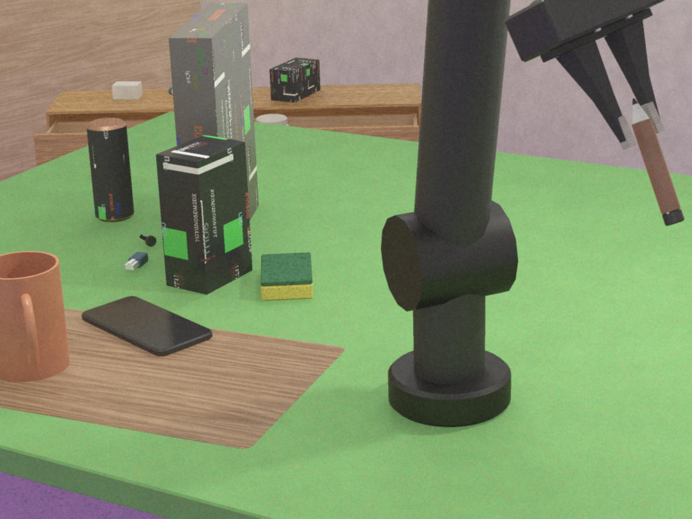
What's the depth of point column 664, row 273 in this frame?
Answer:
approximately 5.7 ft
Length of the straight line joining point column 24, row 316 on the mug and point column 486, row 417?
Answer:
approximately 1.5 ft
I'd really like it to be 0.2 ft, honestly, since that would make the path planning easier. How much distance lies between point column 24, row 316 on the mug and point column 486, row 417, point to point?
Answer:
approximately 1.5 ft
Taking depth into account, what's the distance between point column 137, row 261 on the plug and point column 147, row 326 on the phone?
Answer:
approximately 0.7 ft
